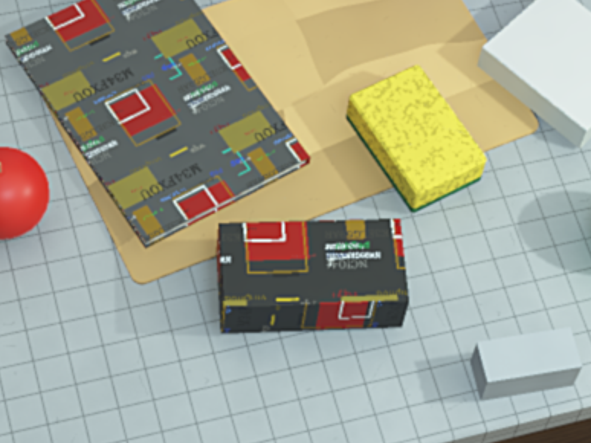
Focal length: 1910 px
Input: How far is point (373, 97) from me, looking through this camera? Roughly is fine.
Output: I'd estimate 1.4 metres.
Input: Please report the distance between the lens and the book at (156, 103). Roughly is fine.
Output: Somewhere near 1.4 metres.
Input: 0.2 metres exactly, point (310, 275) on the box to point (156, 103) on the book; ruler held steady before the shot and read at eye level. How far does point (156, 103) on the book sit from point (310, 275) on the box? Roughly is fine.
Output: Straight line: 0.2 metres.
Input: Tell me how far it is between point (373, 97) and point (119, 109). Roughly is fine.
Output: Straight line: 0.2 metres.
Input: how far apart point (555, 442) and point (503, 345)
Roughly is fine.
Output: Straight line: 1 metre.
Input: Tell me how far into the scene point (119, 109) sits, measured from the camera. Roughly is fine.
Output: Depth: 1.5 metres.
